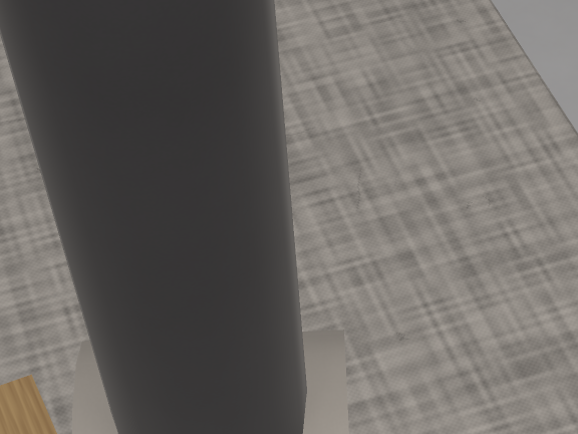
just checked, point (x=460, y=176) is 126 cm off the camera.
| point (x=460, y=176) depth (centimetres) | 126 |
